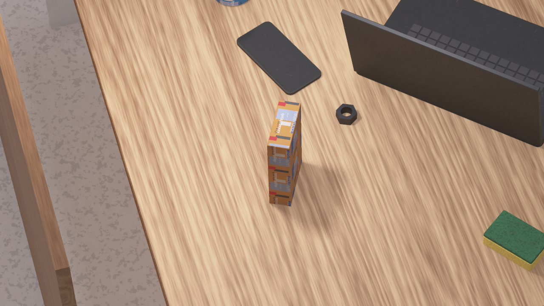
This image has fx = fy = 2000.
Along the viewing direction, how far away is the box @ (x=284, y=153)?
Close to 3.22 m.

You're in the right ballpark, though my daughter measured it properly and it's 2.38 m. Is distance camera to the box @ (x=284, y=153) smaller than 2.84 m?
Yes.

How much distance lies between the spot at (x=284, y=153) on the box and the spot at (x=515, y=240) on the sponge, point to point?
I get 0.3 m.

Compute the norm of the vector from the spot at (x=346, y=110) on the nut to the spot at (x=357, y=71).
Straight line: 0.06 m.

